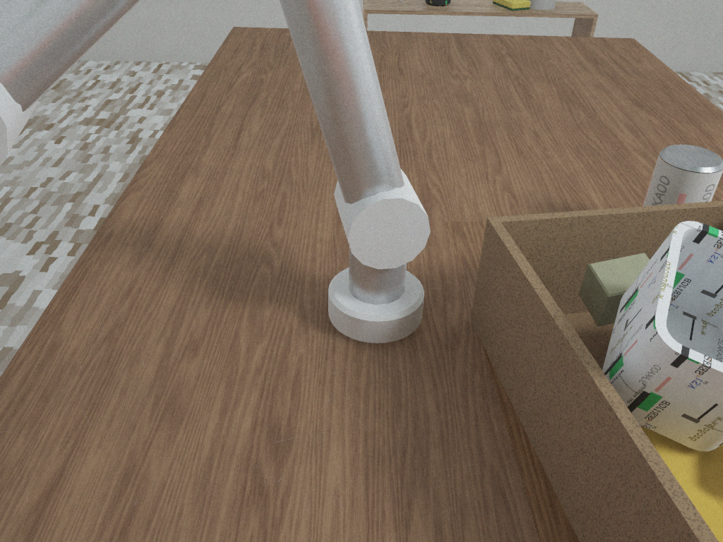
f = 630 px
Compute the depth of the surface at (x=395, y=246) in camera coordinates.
21.7 inches
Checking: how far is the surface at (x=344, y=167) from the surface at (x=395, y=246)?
3.3 inches
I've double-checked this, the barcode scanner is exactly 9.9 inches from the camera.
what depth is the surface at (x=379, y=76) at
49.1 inches
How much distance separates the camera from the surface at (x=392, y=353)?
23.6 inches
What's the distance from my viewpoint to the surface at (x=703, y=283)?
18.9 inches
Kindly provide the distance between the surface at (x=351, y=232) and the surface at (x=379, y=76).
31.3 inches
